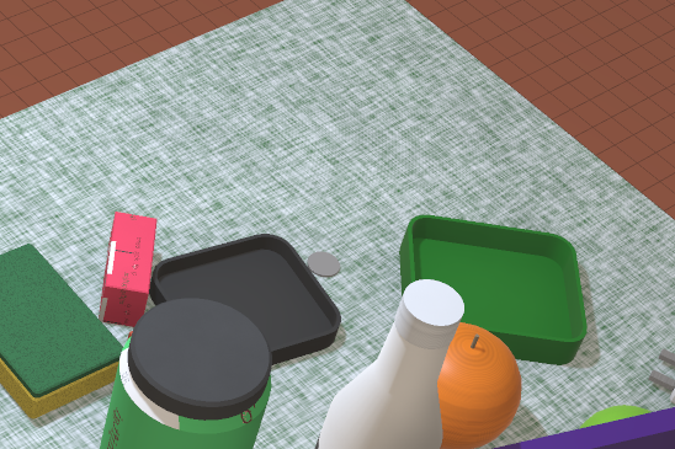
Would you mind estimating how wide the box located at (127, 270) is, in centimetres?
About 3 cm.
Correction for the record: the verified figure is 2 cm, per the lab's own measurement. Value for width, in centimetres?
2 cm.
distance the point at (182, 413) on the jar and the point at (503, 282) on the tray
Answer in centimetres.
About 26 cm.
